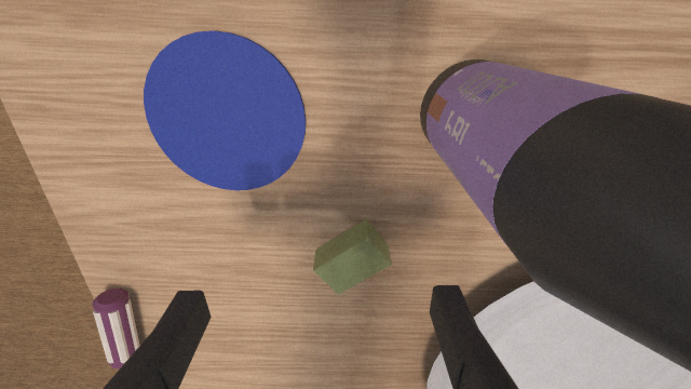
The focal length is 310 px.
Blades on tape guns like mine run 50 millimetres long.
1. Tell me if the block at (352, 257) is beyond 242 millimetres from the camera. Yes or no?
no
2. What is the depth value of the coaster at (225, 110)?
167 millimetres
